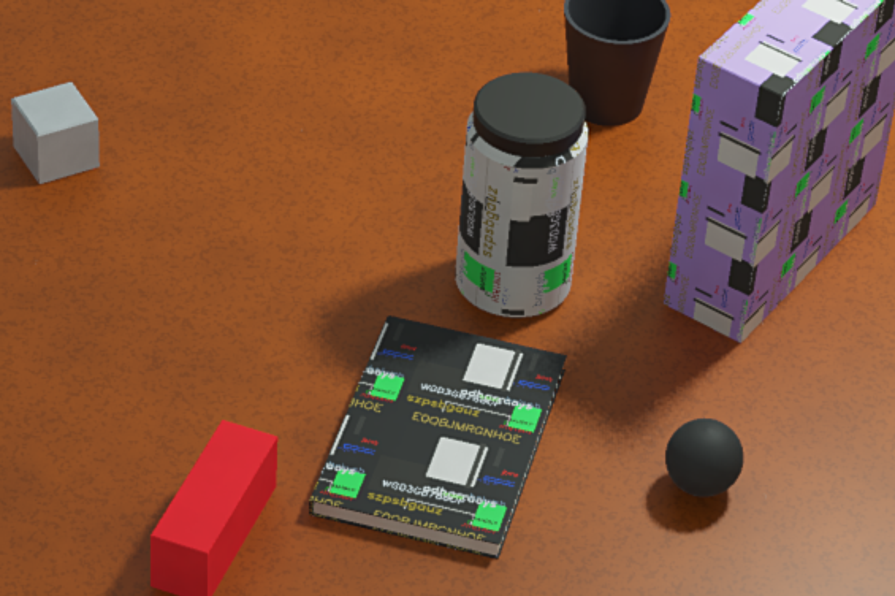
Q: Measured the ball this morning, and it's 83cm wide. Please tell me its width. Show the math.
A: 83cm can't be right, so I'll go by the picture.
Distance: about 192.0 cm
Edges: (666, 458), (743, 458)
Span in the image = 743 - 666 = 77 px
Focal length: about 3150 px
Real span = distance * span in the image / focal length = 192.0 * 77 / 3150 = 4.7 cm
